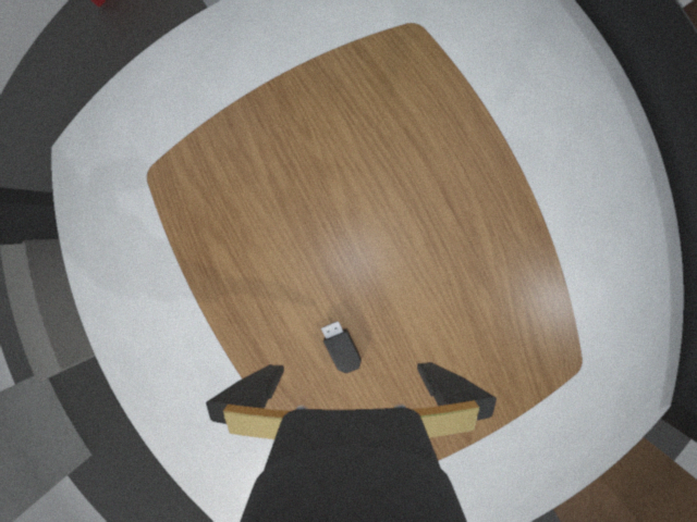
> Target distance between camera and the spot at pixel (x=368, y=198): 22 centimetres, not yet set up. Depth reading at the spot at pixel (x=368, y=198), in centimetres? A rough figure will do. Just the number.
20
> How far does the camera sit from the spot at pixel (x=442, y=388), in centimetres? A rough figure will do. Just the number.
11
